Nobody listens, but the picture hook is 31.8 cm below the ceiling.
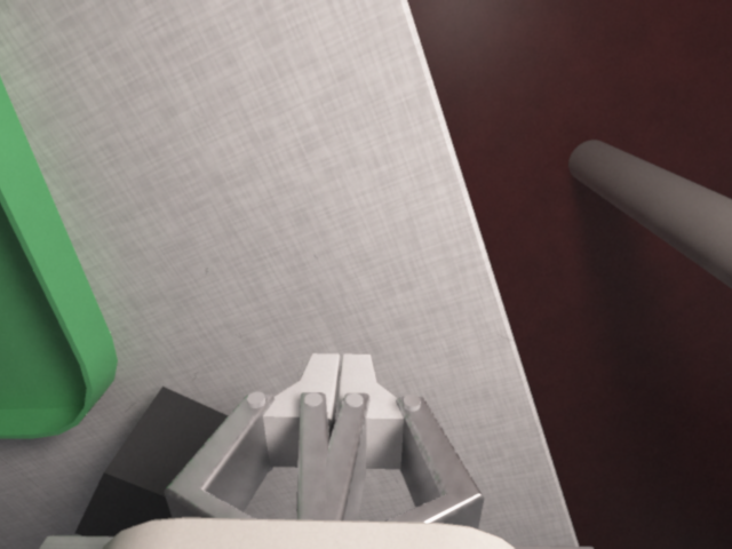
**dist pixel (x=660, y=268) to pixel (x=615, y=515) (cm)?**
99

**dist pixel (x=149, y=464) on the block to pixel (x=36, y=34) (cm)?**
17.6

